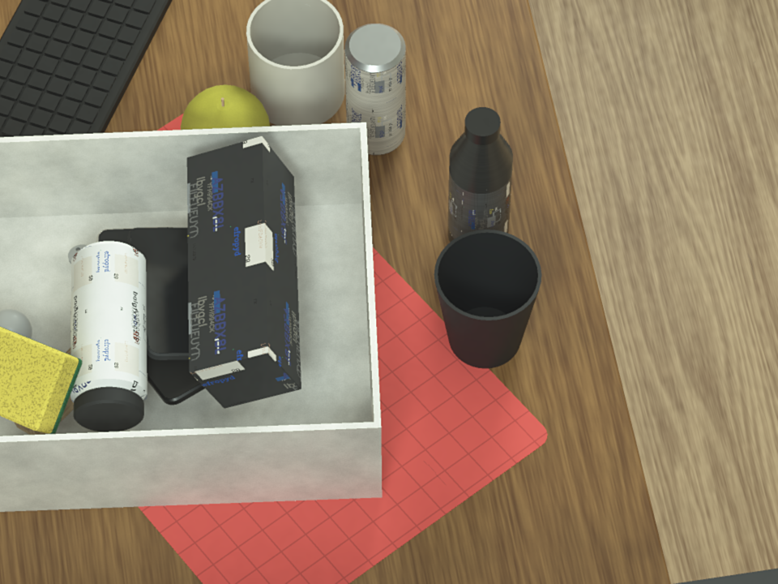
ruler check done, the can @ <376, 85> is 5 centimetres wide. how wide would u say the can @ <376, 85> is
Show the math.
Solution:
True size ≈ 5.0 cm (as stated)
No estimate is needed, so the answer is 5.0 cm.
